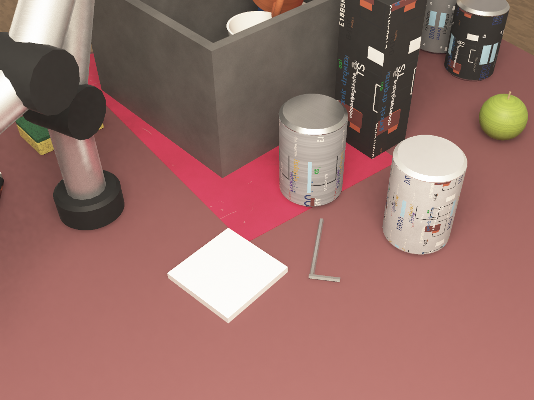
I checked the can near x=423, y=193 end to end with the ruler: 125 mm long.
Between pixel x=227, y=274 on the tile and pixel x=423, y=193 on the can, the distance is 211 mm.
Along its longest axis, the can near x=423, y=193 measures 125 mm.
